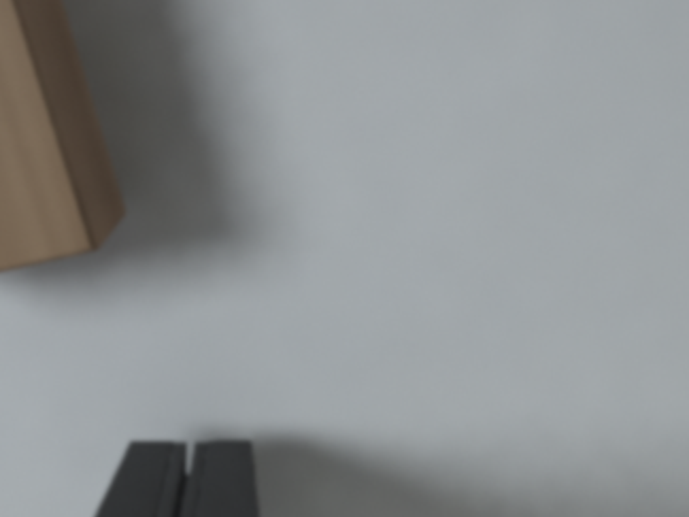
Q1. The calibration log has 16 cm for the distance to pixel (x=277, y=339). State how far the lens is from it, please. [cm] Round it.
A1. 16 cm

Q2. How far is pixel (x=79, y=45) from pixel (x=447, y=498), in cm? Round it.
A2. 10 cm

